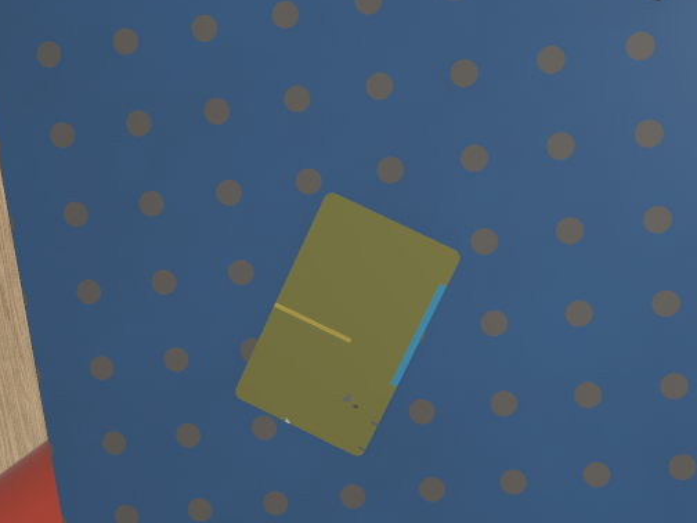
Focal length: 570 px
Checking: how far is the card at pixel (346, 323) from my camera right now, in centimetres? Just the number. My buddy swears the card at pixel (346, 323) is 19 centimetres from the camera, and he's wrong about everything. 21.3
